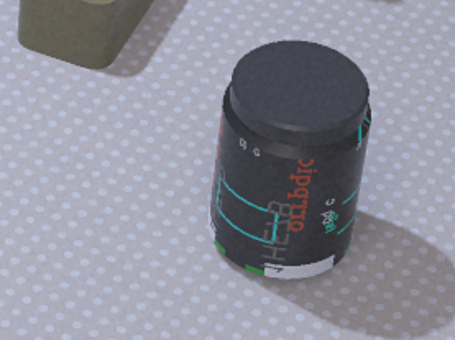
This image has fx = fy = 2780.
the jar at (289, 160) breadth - 0.08 m.
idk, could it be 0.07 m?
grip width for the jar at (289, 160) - 0.08 m.
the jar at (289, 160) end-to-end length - 0.14 m.
